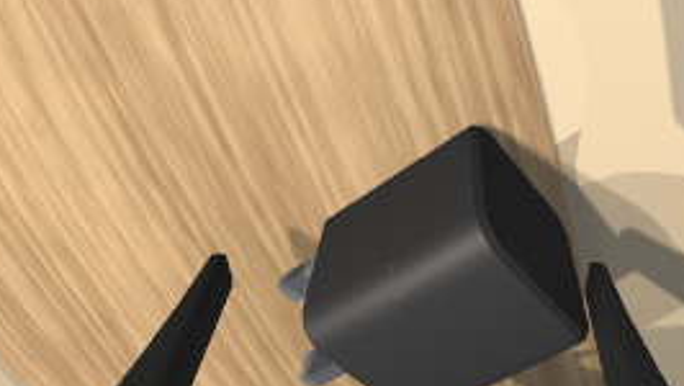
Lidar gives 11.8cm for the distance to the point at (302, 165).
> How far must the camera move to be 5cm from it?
It works out to 6.8cm.
